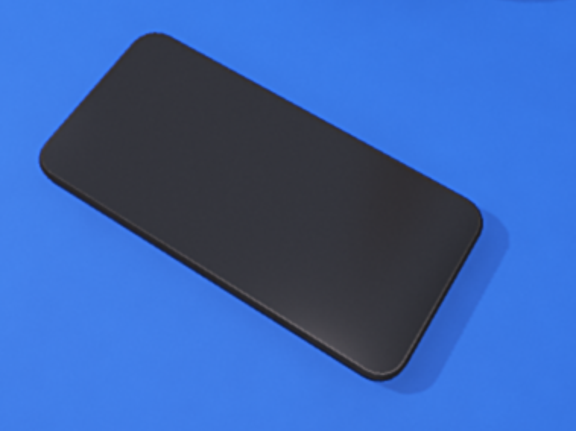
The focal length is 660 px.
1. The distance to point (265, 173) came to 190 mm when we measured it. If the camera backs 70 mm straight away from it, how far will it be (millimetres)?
260 mm
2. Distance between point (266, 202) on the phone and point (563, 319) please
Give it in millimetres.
87 mm
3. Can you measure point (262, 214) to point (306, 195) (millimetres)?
14 mm
